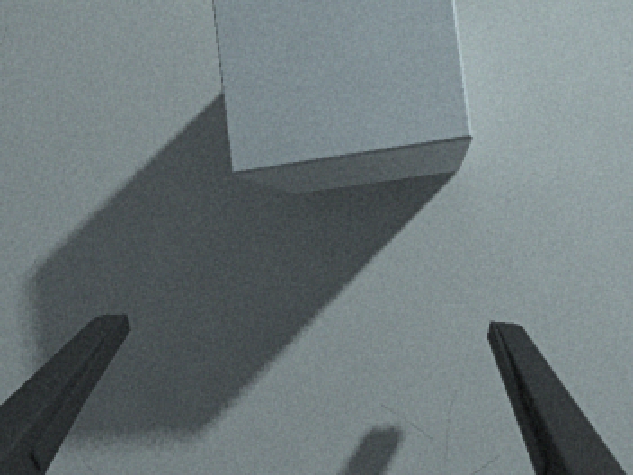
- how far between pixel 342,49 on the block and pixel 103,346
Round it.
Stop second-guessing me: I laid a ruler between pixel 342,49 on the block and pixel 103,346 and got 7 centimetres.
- 7 centimetres.
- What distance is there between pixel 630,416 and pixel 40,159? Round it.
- 17 centimetres.
